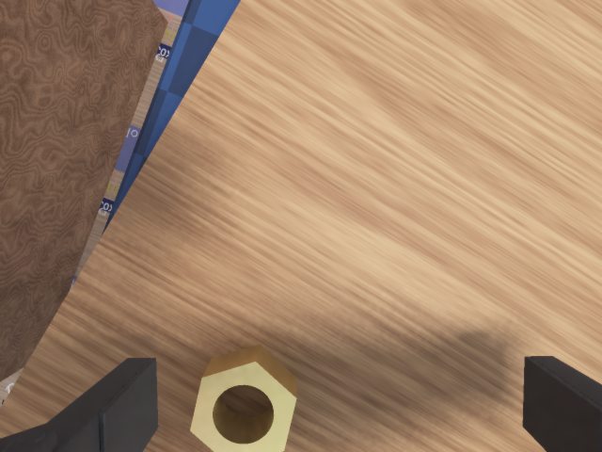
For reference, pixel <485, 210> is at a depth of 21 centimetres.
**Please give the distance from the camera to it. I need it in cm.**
That's given as 21 centimetres.

